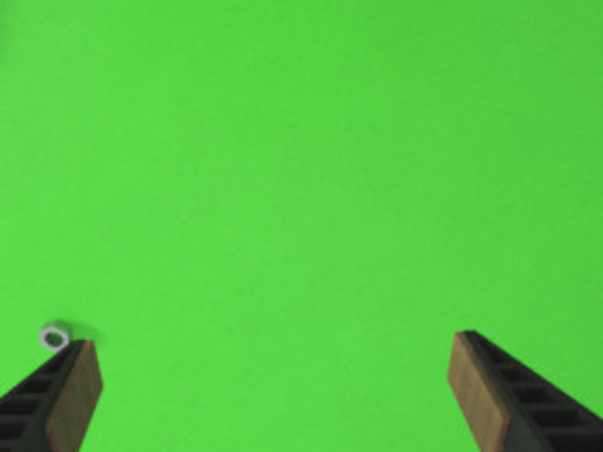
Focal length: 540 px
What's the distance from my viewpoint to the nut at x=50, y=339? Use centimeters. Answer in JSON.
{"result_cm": 30}
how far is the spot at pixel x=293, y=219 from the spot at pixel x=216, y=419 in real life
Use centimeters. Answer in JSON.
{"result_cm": 14.9}
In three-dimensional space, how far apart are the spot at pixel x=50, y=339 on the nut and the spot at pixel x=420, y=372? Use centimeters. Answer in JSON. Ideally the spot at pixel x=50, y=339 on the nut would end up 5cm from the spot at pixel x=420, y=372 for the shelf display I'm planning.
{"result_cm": 22}
